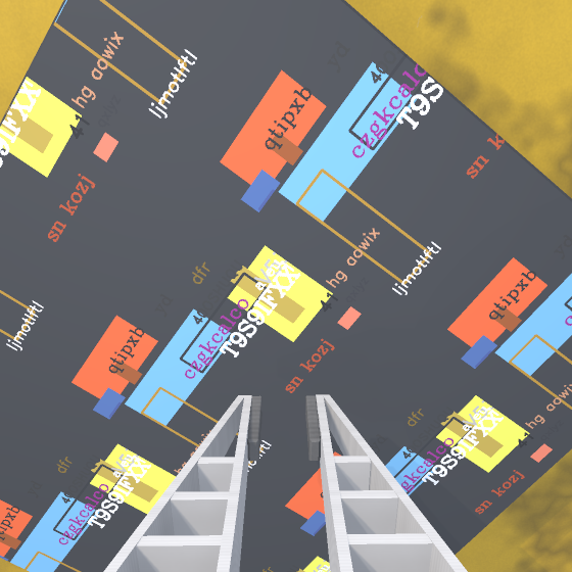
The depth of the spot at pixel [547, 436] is 14.6 centimetres.
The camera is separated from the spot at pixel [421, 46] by 13.6 centimetres.
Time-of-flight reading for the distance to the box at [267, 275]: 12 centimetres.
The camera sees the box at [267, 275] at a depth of 12 centimetres.
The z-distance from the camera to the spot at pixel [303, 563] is 15.1 centimetres.
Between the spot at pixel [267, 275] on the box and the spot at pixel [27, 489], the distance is 9.9 centimetres.
